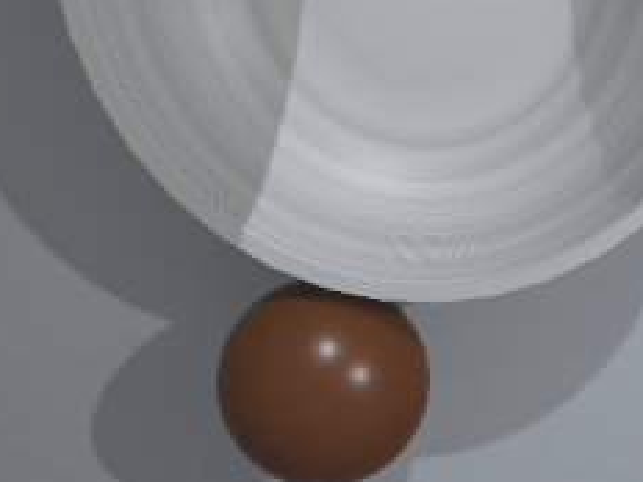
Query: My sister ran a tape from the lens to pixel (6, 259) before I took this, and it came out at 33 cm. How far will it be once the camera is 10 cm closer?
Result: 23 cm
